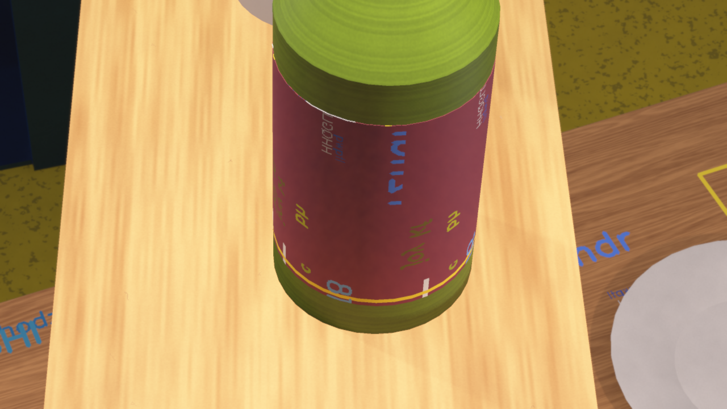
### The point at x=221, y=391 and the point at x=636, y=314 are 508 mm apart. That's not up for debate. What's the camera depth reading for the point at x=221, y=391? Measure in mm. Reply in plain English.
The z-distance from the camera to the point at x=221, y=391 is 467 mm.

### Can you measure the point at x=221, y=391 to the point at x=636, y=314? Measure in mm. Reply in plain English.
Measured in 3D, the distance from the point at x=221, y=391 to the point at x=636, y=314 is 508 mm.

